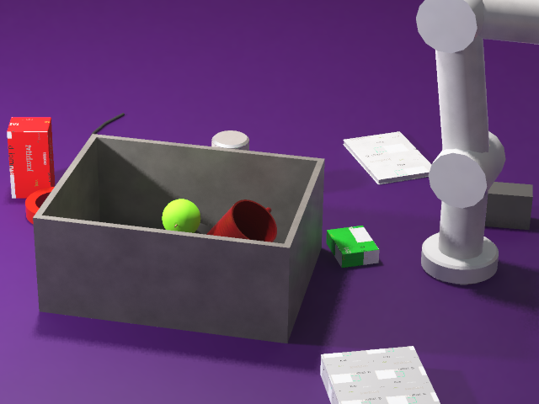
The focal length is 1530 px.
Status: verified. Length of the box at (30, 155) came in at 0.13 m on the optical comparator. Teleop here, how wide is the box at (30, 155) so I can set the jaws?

0.07 m wide.

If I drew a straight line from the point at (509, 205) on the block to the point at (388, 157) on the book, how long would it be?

I get 0.31 m.

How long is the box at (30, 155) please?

It's 0.13 m long.

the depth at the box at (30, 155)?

2.66 m from the camera.

